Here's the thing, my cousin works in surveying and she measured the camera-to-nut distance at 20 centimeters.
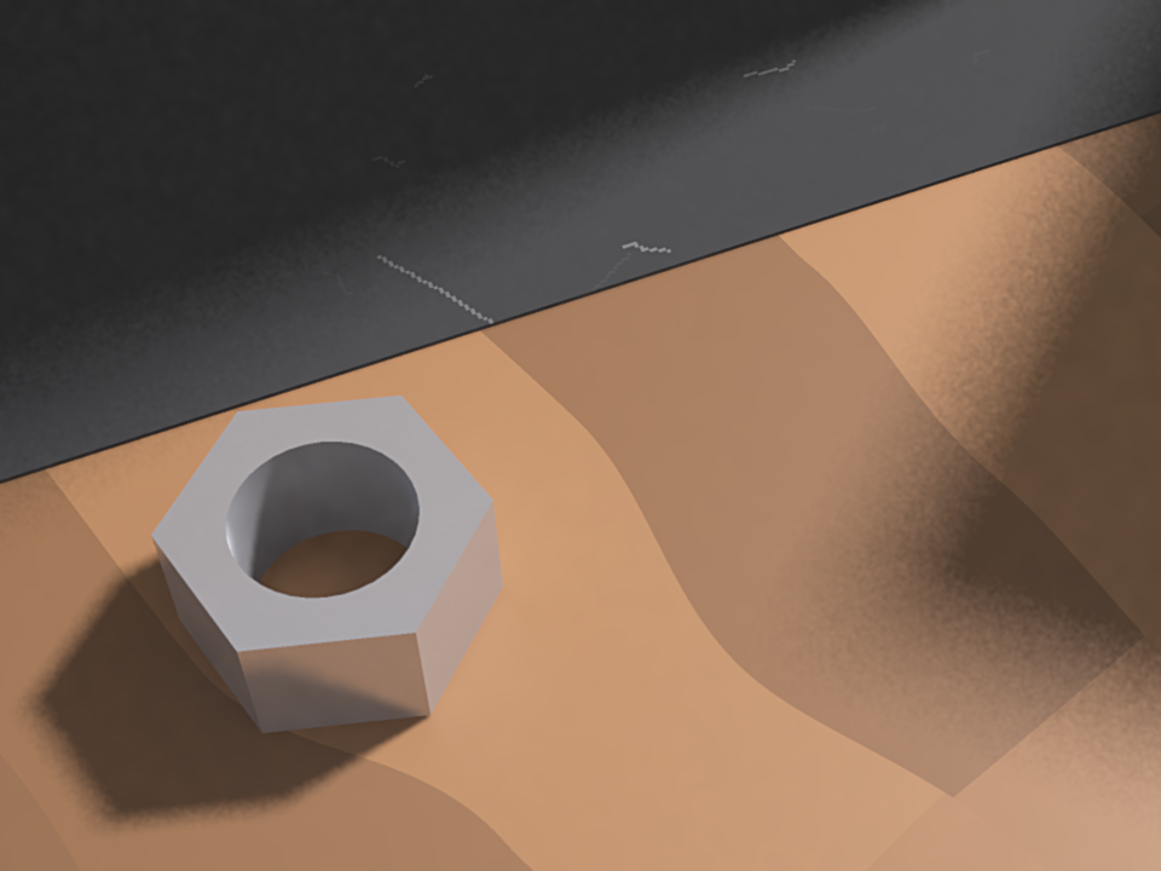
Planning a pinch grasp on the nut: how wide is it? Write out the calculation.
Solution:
Distance from the camera = 20.0 cm (your figure)
Edges: (167, 581), (498, 545)
Apparent span = sqrt((498 - 167)^2 + (581 - 545)^2) = 333 px
Focal length: about 2090 px
Actual span = distance from the camera * apparent span / focal length = 20.0 * 333 / 2090 = 3.2 cm
